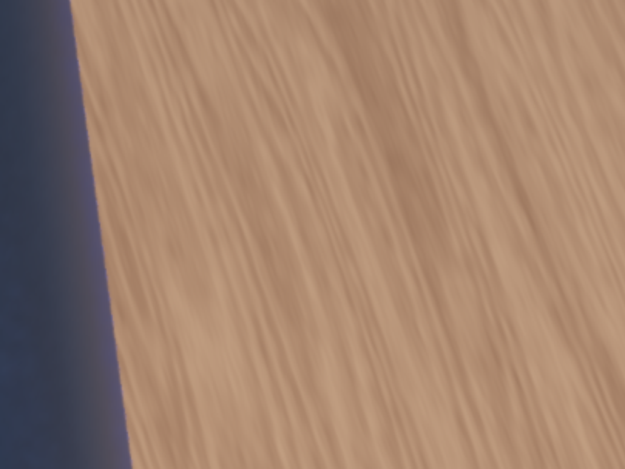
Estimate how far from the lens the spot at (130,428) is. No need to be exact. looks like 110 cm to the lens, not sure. approximately 85 cm
